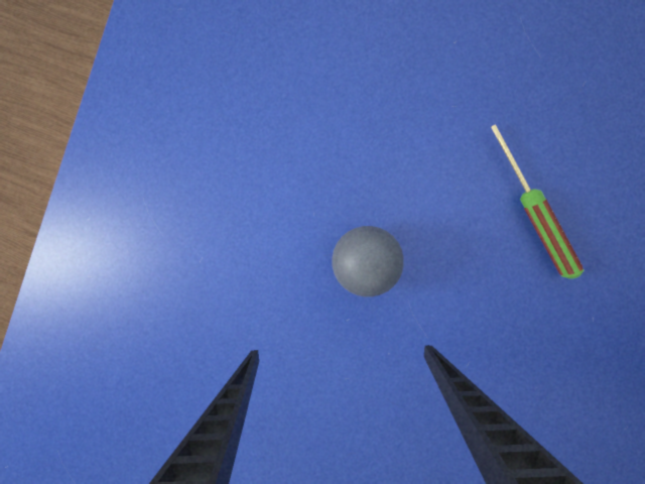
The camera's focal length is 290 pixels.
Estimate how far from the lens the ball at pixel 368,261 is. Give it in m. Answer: approx. 0.181m
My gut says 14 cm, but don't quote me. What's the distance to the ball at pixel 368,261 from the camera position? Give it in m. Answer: approx. 0.181m
